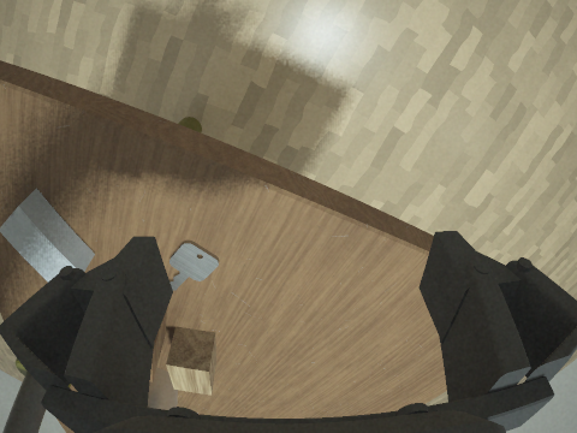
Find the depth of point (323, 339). Its depth is about 0.251 meters.
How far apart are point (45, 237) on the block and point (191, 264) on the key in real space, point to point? It comes to 0.099 meters.
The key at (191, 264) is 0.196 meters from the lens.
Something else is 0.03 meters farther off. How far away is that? It works out to 0.226 meters.
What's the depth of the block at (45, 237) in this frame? Depth: 0.16 meters.
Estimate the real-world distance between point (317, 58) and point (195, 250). It comes to 0.93 meters.
